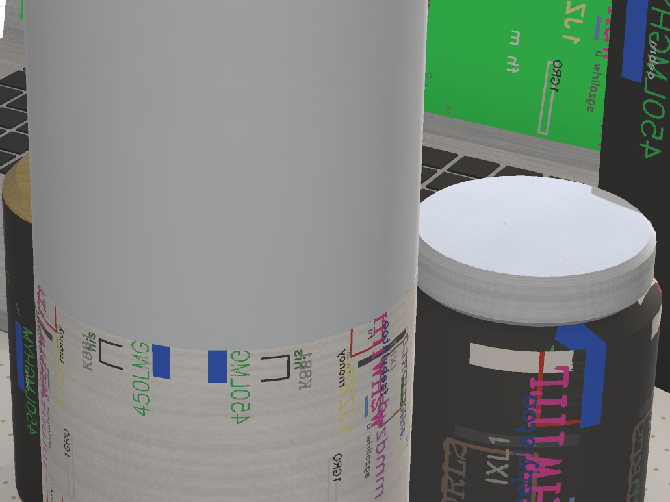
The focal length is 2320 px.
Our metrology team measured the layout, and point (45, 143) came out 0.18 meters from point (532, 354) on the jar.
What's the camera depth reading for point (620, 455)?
0.66 meters

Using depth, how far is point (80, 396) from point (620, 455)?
0.195 meters

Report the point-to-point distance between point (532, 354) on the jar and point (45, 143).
0.18 meters

